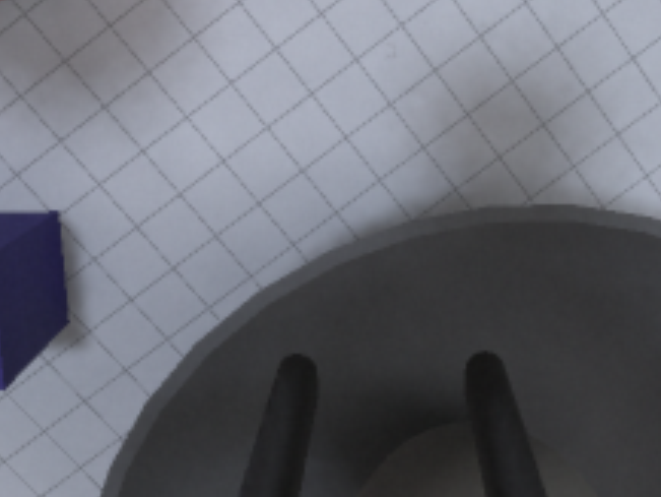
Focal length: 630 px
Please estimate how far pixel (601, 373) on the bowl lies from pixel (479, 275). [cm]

4.6 cm.

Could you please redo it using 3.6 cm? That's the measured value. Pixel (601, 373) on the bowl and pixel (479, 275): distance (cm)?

3.6 cm.

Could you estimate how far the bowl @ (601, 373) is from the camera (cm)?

12.6 cm.

